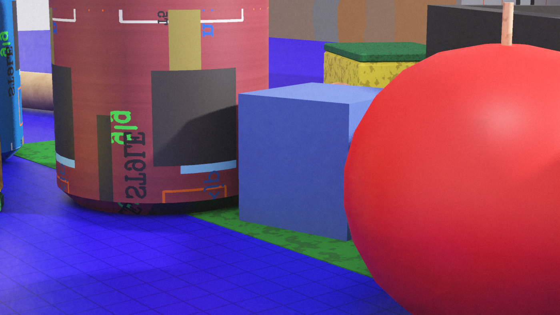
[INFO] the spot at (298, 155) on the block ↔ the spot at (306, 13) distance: 367.7 centimeters
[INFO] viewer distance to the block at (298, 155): 31.5 centimeters
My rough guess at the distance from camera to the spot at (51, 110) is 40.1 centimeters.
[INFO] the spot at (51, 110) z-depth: 61.1 centimeters
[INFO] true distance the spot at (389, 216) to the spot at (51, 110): 44.6 centimeters
